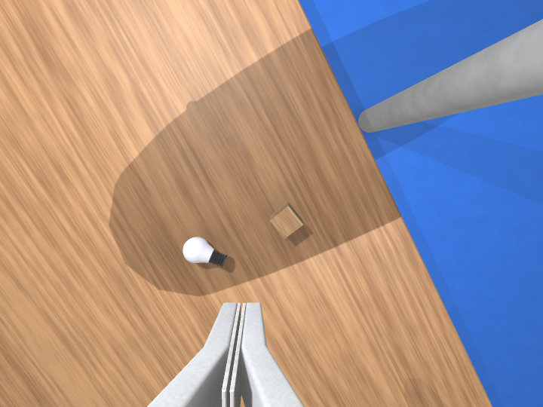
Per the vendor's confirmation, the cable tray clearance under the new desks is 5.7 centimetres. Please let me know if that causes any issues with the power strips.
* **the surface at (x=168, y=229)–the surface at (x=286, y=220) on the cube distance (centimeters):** 14.7
